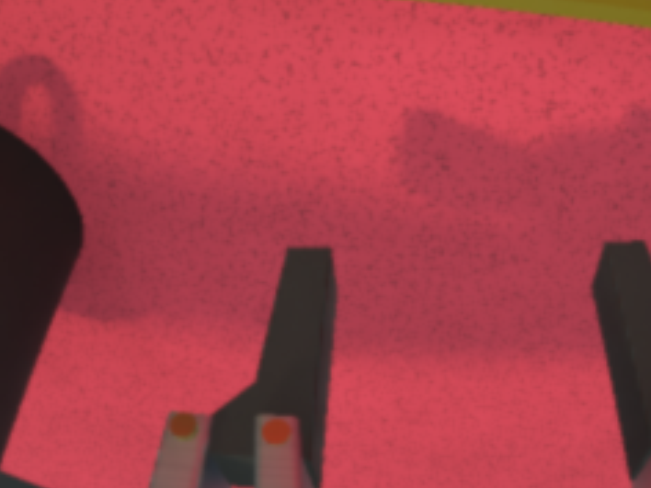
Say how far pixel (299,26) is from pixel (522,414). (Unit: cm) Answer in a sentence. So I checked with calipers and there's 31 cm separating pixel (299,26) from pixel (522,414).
Measured in 3D, the distance from pixel (299,26) to pixel (522,414) is 31 cm.

